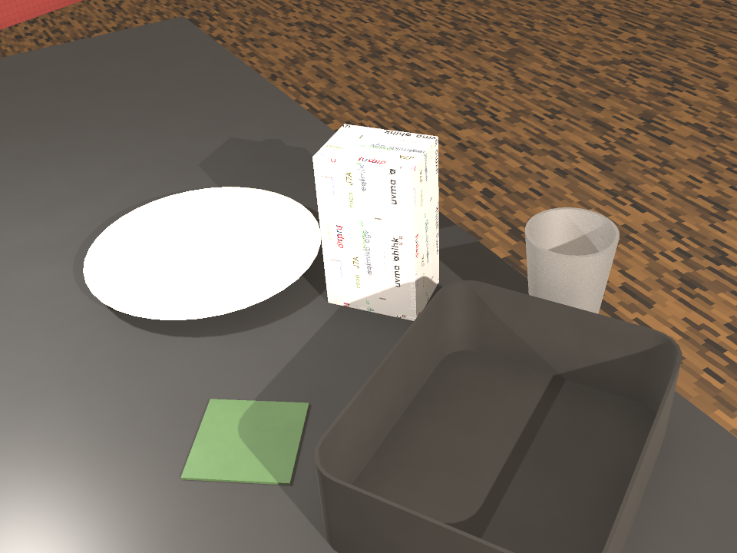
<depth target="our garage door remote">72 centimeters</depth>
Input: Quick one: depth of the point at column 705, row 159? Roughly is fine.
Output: about 240 centimeters
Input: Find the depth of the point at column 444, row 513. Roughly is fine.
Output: about 60 centimeters
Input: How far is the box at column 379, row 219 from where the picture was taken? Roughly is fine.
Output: about 73 centimeters
